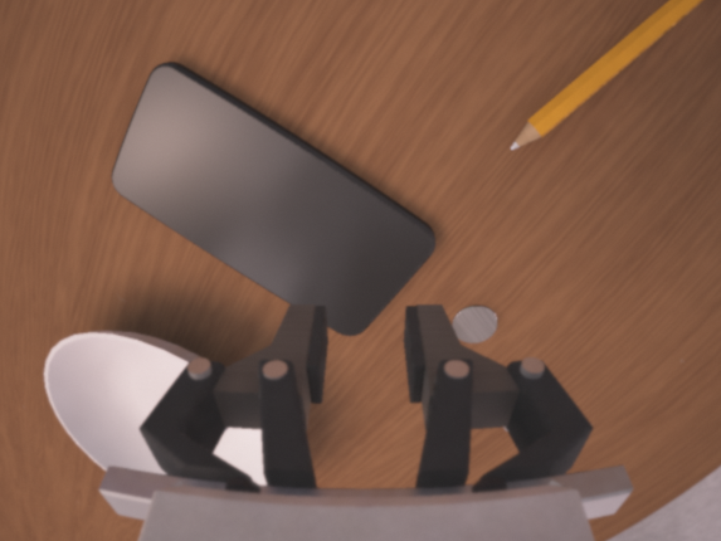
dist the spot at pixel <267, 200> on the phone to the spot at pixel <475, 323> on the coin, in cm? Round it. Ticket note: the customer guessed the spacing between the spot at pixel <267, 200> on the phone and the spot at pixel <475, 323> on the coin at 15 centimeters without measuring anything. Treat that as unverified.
12
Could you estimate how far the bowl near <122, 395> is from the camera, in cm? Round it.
29
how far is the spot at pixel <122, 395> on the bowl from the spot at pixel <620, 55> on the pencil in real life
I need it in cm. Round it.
37
